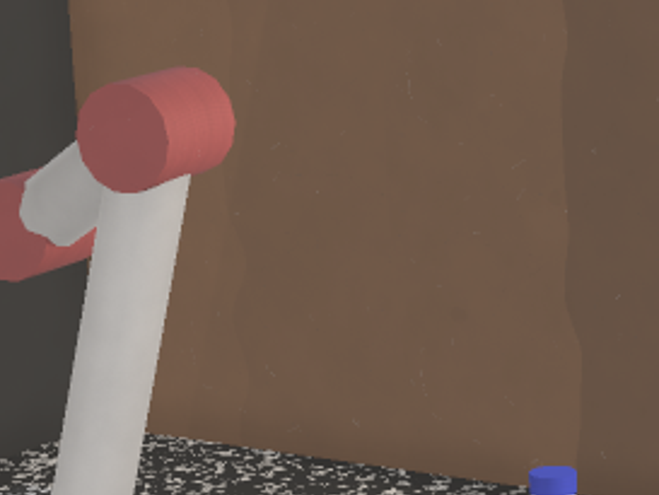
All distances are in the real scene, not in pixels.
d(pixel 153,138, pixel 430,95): 0.7 m.
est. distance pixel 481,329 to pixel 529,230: 0.1 m.
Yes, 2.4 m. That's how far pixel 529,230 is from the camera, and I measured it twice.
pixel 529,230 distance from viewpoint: 2.4 m.
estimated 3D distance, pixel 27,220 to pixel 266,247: 0.66 m.
